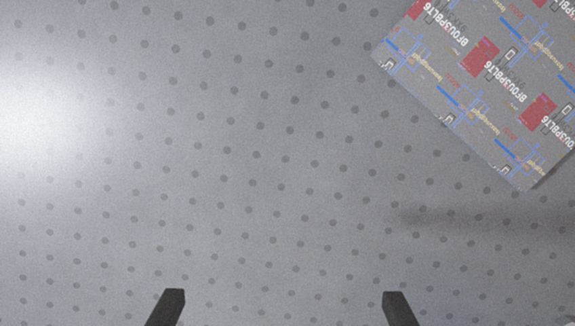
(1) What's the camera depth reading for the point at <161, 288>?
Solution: 27.1 cm
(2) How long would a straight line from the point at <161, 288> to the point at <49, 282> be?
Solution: 8.7 cm
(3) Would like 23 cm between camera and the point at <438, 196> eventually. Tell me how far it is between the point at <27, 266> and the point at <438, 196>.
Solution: 31.3 cm
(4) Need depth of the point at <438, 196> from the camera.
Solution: 25 cm
